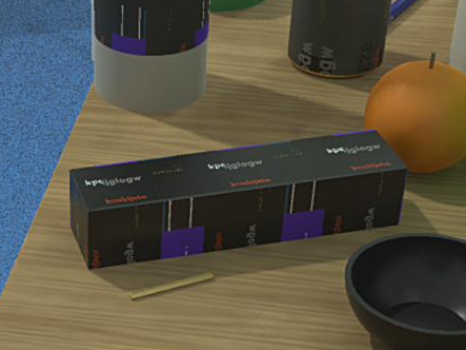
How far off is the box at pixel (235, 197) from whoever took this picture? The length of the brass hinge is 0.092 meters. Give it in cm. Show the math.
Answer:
True size ~ 19.0 cm
Edge pixels: (71, 220), (406, 176)
Size in pixels = sqrt((406 - 71)**2 + (220 - 176)**2) = 338 px
Focal length ~ 1300 px
Depth = focal length * true size / size in pixels = 1300 * 19.0 / 338 = 73.1 cm
